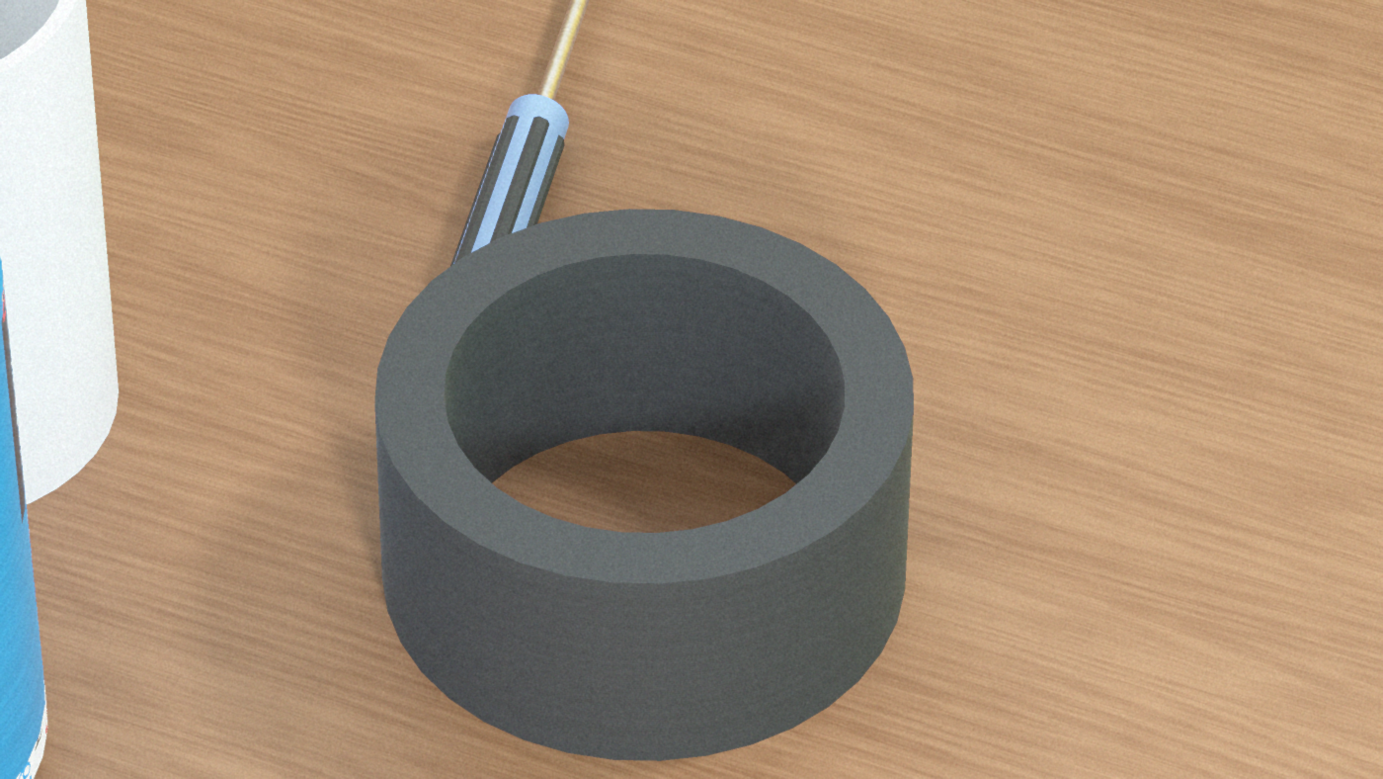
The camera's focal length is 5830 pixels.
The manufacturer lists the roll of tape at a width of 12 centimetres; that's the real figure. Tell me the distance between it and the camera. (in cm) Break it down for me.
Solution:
Actual span = 12.0 cm (your figure)
Edge pixels: (378, 484), (909, 484)
Span in pixels = 909 - 378 = 531 px
Distance = focal length × actual span / span in pixels = 5830 × 12.0 / 531 = 131.8 cm
